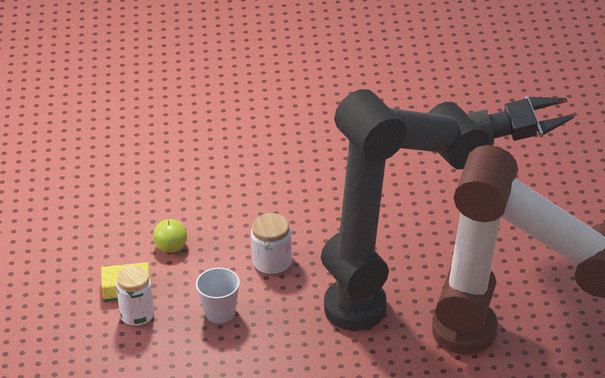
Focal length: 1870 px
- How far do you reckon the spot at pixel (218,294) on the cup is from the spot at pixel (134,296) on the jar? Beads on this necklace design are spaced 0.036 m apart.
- about 0.18 m
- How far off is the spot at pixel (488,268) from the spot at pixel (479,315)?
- about 0.1 m
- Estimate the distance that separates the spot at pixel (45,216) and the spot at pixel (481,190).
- about 1.07 m
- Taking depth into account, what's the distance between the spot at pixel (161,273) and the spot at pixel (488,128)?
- about 0.74 m
